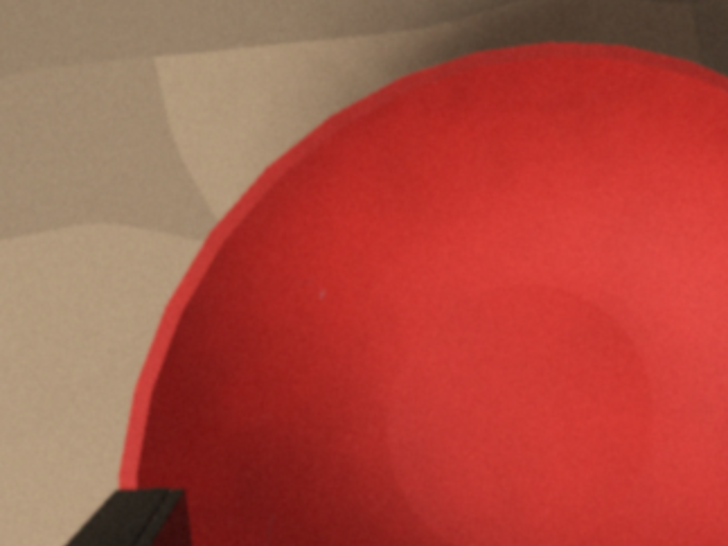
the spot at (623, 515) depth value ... 9 inches
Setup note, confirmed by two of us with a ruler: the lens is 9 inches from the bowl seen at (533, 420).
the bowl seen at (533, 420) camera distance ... 9 inches
